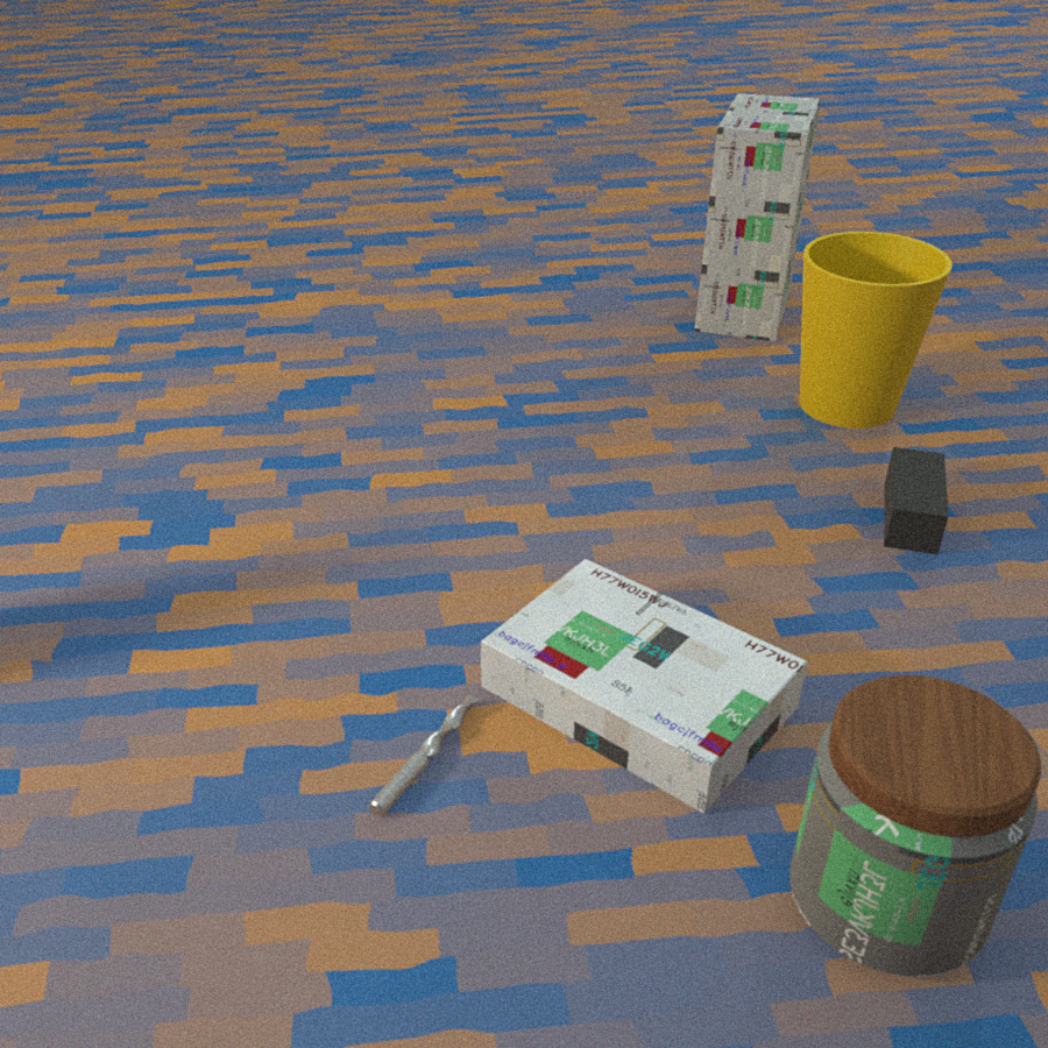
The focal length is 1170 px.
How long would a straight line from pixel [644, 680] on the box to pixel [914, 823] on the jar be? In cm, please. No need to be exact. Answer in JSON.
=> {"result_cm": 16}
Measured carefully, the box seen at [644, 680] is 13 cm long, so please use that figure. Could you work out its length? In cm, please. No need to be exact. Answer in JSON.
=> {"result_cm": 13}
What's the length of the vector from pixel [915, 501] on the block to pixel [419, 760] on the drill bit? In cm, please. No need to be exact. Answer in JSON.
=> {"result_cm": 33}
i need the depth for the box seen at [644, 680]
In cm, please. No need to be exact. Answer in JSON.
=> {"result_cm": 54}
